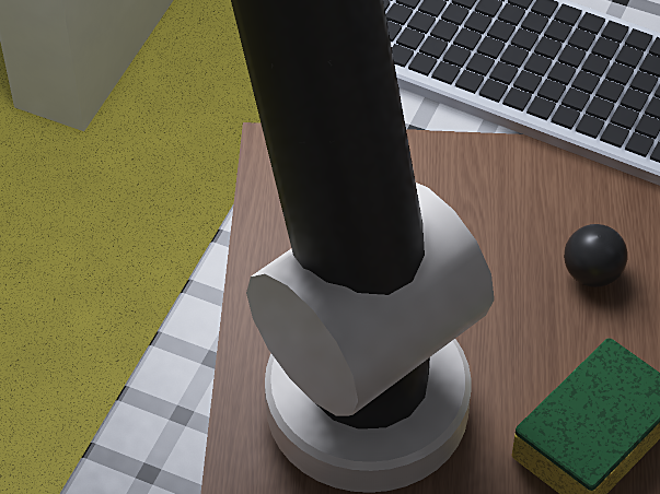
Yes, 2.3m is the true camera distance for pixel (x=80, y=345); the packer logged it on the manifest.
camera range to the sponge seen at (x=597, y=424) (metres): 1.183
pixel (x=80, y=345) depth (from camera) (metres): 2.3
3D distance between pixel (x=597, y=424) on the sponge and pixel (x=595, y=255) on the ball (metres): 0.133
